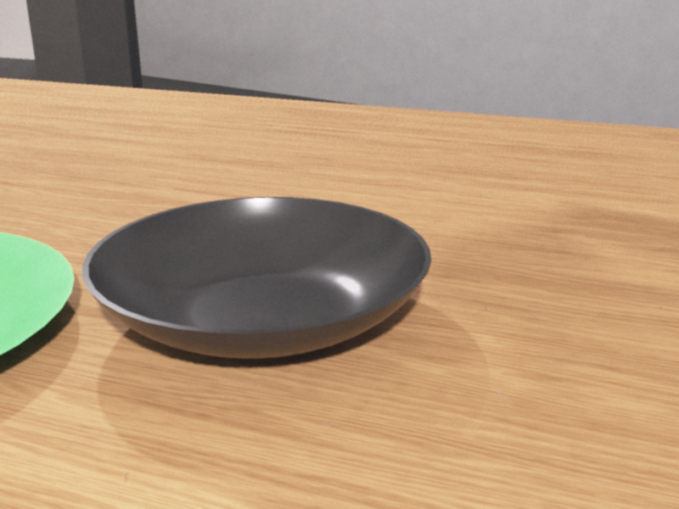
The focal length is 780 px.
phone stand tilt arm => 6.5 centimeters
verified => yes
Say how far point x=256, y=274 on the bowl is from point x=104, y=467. 17 centimeters
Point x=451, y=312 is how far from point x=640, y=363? 9.5 centimeters
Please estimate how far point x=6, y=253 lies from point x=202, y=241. 11 centimeters
